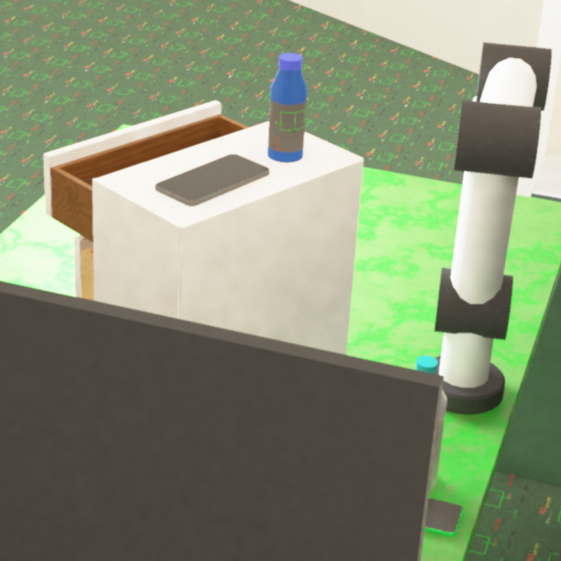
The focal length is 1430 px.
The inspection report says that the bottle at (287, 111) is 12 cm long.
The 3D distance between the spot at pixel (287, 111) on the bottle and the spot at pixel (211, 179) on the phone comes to 12 cm.
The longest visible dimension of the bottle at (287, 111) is 12 cm.
